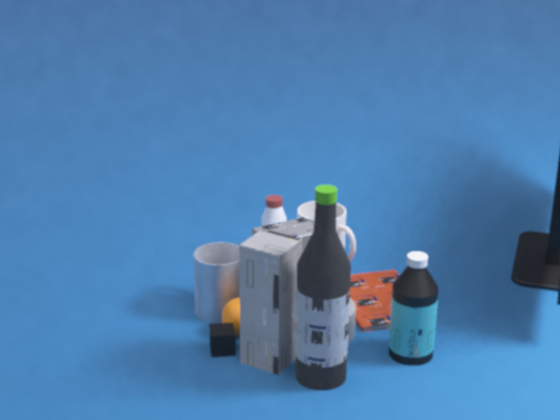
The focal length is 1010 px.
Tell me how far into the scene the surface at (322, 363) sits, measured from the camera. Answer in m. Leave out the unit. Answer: 1.44
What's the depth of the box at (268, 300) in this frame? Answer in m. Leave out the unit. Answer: 1.45
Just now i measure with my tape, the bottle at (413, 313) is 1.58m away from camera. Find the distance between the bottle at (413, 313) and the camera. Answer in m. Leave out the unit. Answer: 1.58
